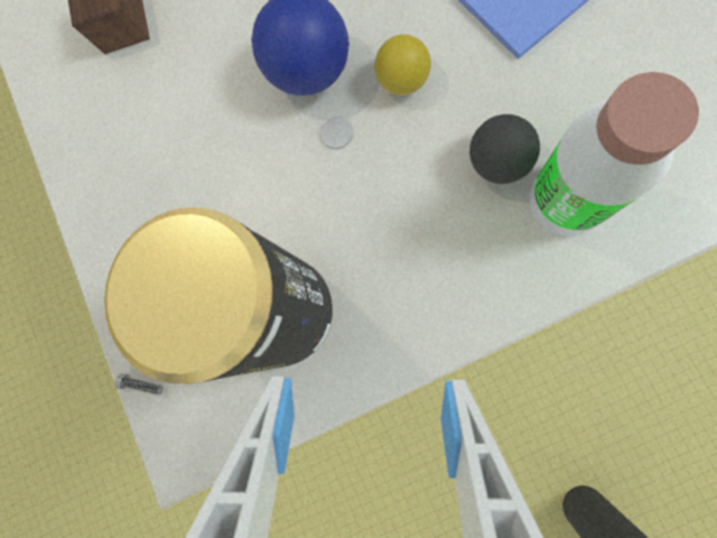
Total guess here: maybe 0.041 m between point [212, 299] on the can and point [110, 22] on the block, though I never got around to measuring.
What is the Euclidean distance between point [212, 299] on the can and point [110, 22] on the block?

About 0.241 m

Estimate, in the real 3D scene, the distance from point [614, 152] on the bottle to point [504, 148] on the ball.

About 0.077 m

